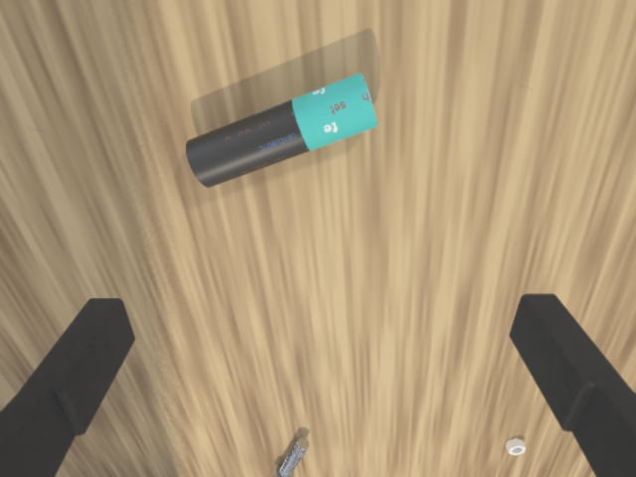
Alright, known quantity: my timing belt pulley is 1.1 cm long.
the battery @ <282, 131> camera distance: 13 cm
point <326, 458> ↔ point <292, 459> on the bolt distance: 3 cm
